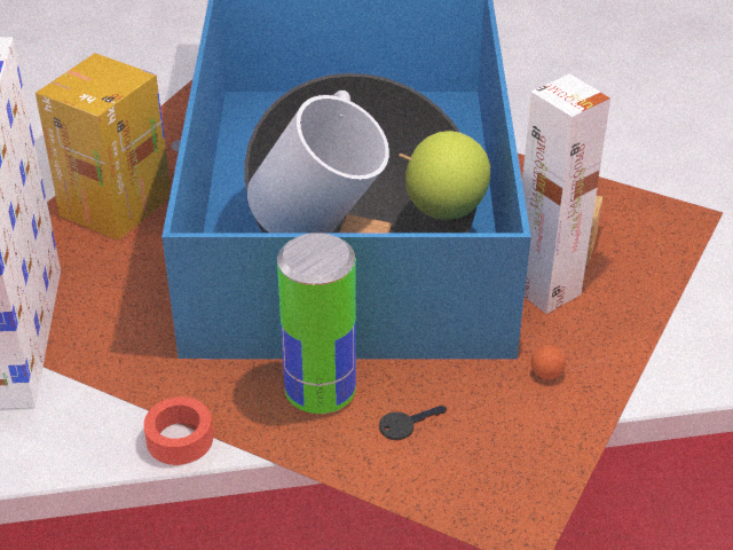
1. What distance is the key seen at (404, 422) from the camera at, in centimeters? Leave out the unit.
91
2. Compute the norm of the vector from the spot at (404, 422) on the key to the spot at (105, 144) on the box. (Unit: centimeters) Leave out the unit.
33
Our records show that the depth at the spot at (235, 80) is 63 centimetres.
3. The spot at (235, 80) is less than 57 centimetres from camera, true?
No.
